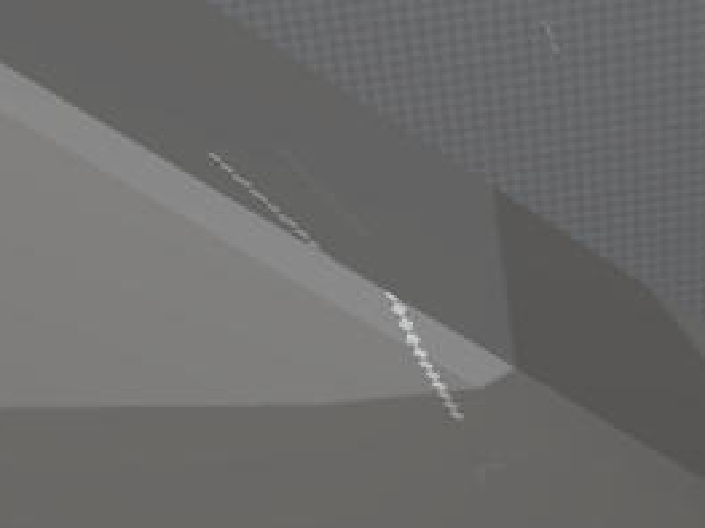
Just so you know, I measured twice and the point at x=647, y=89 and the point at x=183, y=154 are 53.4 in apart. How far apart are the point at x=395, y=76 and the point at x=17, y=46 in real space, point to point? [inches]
I get 51.7 in.
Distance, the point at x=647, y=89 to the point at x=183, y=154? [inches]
According to the information above, 53.4 in.
